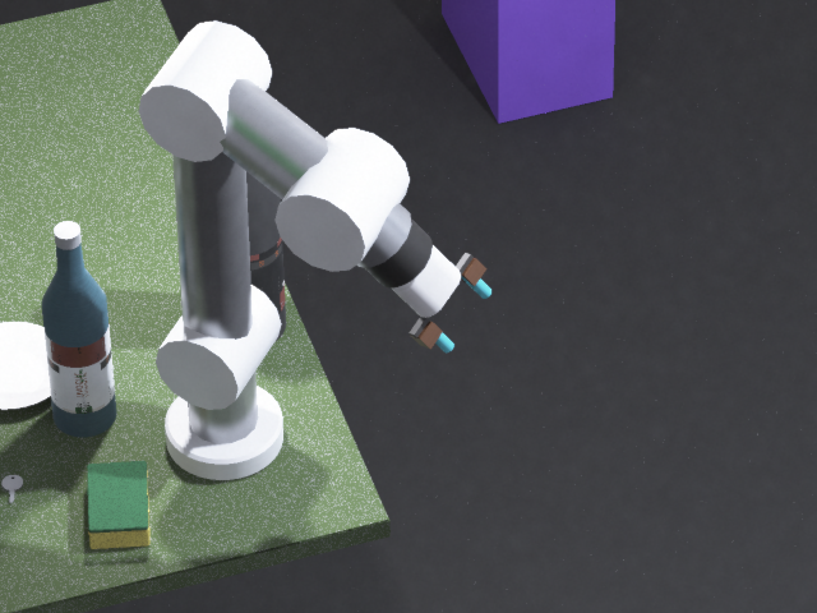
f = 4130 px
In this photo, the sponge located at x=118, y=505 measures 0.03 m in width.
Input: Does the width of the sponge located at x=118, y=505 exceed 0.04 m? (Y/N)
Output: N
